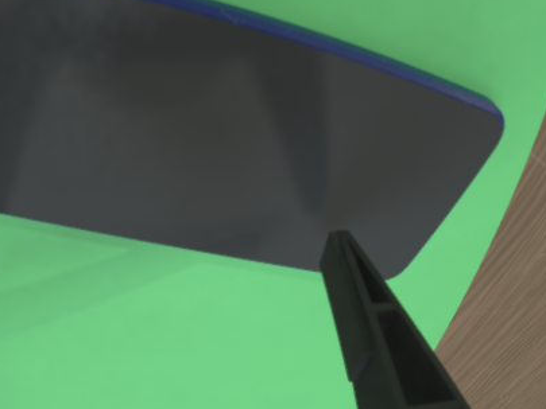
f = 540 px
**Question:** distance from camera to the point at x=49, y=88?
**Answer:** About 4.5 inches

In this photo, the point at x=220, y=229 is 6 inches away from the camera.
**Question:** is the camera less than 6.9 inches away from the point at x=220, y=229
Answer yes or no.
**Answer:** Yes

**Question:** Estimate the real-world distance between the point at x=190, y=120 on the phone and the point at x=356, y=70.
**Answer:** About 1.6 inches

